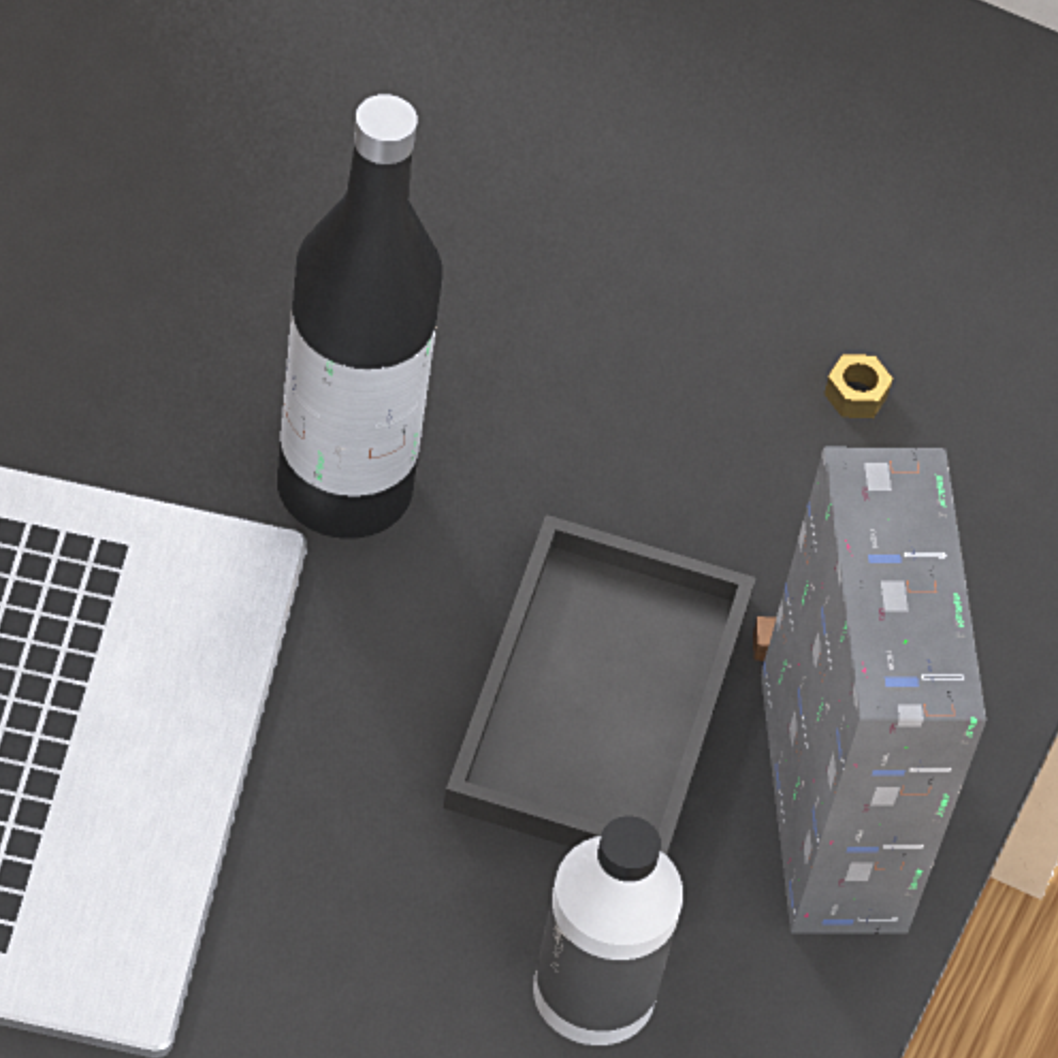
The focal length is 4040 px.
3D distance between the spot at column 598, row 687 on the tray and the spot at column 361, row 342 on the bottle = 0.24 m
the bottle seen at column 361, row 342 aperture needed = 0.07 m
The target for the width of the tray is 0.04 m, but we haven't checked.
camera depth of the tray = 2.19 m
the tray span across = 0.12 m
